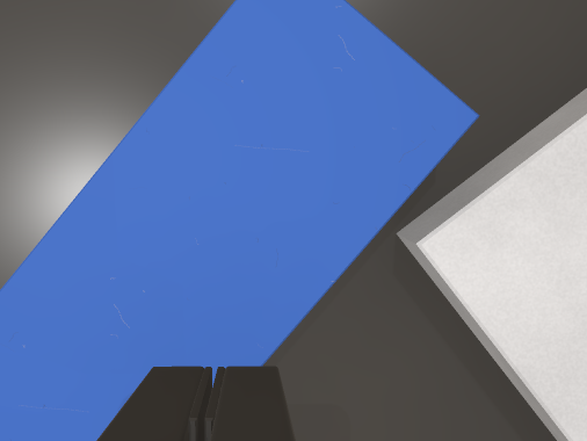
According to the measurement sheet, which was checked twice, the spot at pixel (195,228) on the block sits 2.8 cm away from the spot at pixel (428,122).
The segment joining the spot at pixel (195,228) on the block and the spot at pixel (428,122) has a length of 2.8 cm.
